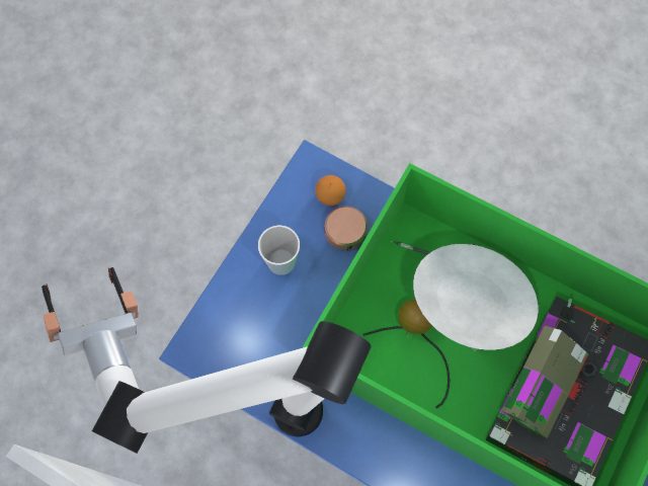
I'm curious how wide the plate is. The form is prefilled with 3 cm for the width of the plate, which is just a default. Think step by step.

Distance ~ 154.9 cm
Edges: (417, 267), (534, 326)
Span in pixels = sqrt((534 - 417)**2 + (326 - 267)**2) = 131 px
Focal length ~ 860 px
Physical span = distance * span in pixels / focal length = 154.9 * 131 / 860 = 23.6 cm
